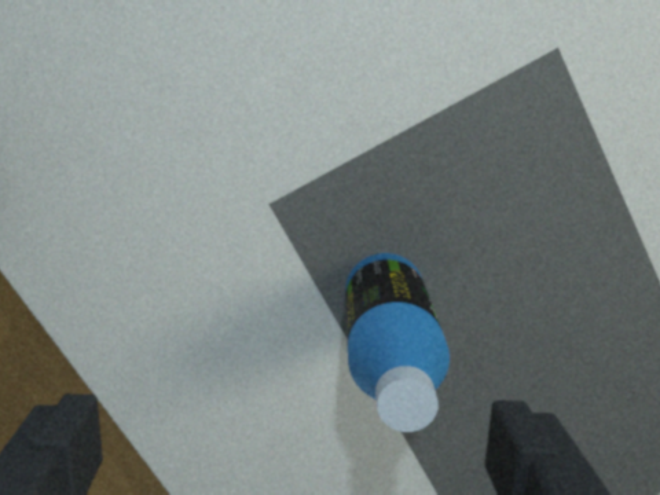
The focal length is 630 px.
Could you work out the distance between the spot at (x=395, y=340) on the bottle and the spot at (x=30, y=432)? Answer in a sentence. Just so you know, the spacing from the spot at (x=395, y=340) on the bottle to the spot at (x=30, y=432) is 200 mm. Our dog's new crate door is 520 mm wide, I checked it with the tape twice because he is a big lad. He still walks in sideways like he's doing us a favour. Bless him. As the crow flies, the spot at (x=395, y=340) on the bottle to the spot at (x=30, y=432) is 200 mm.
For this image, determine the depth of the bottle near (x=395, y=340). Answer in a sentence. The scene depth at the bottle near (x=395, y=340) is 268 mm.
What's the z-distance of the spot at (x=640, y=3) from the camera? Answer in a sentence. Measured from the camera, the spot at (x=640, y=3) is 324 mm away.
